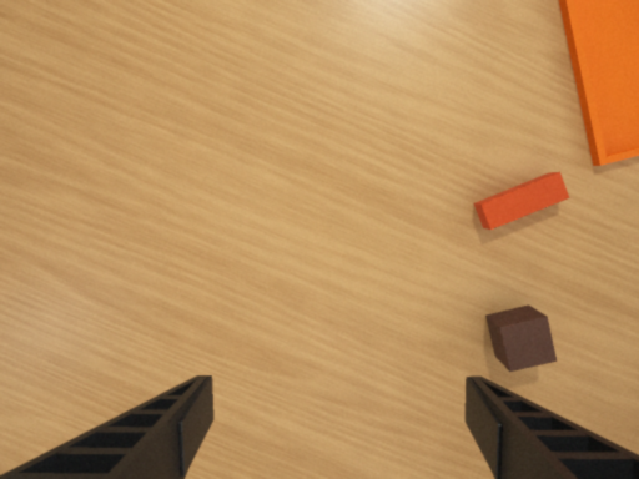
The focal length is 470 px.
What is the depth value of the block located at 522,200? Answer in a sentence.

The camera is separated from the block located at 522,200 by 406 millimetres.

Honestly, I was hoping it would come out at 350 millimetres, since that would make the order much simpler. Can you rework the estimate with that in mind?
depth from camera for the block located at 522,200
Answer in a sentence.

The z-distance from the camera to the block located at 522,200 is 406 millimetres.

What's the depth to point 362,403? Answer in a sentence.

Point 362,403 is at a depth of 454 millimetres.

